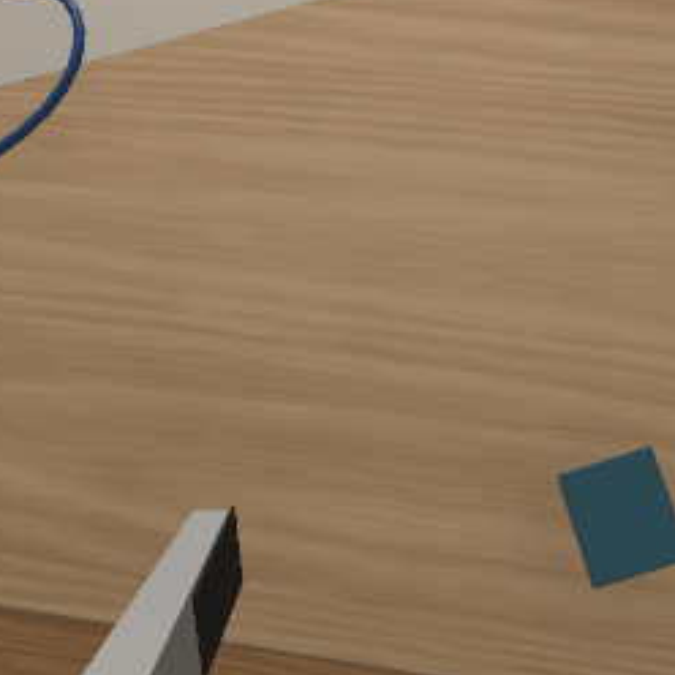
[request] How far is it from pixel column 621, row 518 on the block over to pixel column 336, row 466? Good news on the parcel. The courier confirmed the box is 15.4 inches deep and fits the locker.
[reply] Roughly 4.7 inches.
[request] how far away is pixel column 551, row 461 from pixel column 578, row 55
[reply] Close to 7 inches.
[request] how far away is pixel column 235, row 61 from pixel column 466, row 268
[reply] approx 5.8 inches
